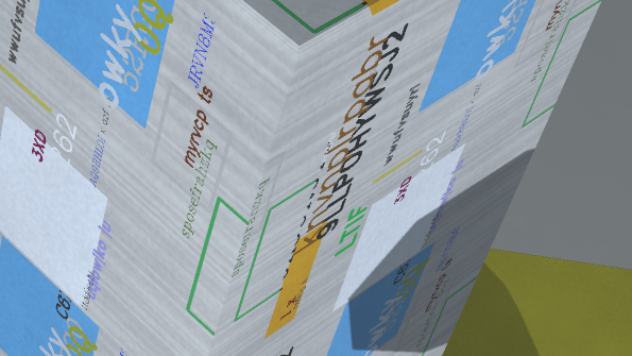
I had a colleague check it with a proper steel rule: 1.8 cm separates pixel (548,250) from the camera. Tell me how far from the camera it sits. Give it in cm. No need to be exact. 1.8 cm can't be right. It looks like about 146 cm.
